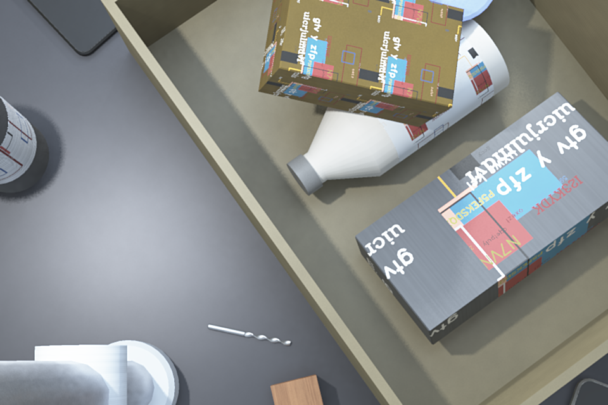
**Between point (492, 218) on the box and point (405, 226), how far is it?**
2.6 inches.

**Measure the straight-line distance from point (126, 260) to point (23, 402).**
15.2 inches.

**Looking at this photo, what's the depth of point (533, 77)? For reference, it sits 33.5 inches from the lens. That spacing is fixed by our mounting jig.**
33.5 inches.

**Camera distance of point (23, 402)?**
17 inches.

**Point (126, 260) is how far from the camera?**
32.6 inches.

